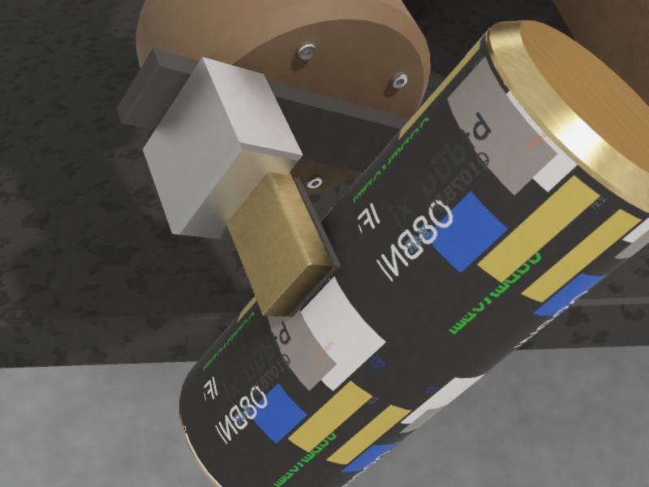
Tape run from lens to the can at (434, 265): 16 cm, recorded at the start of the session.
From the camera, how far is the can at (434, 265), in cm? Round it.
The stated value is 16 cm.

